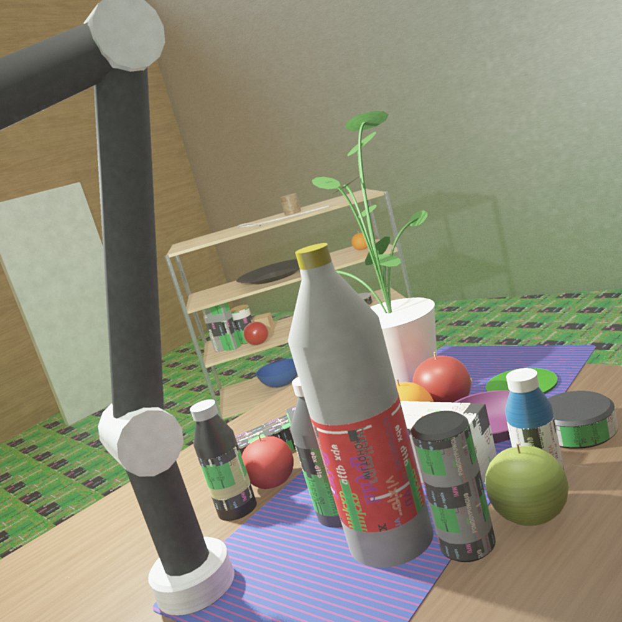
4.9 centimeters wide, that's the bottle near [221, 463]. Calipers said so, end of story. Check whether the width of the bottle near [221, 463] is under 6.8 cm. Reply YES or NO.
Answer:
YES
